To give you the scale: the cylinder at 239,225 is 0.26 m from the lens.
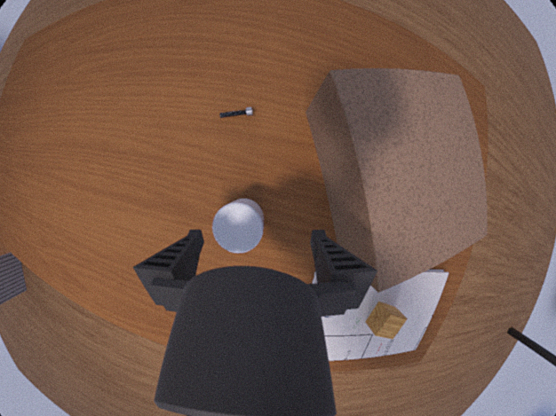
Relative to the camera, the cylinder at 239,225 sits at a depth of 0.26 m.
